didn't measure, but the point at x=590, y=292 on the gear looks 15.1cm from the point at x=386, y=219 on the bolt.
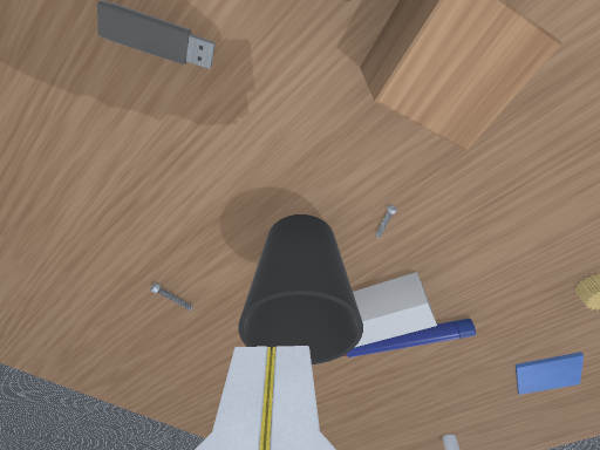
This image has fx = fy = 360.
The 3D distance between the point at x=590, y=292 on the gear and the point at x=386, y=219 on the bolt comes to 17.6cm.
